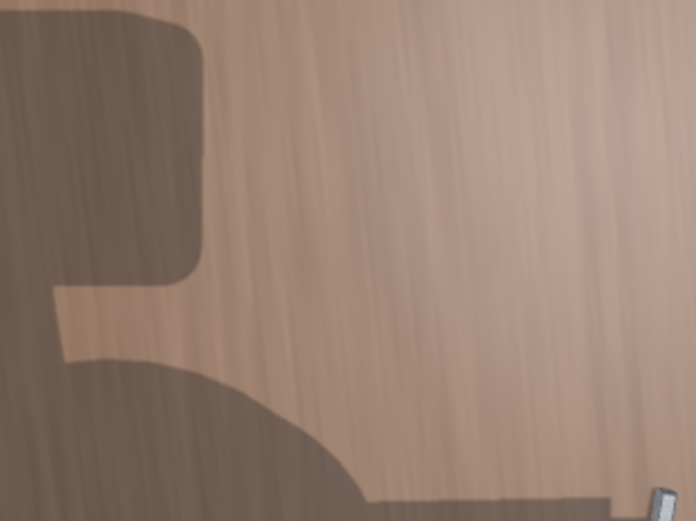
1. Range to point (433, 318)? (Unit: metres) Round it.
I'd estimate 0.17 metres.
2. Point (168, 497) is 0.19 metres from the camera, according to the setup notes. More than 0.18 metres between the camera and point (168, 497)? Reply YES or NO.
YES
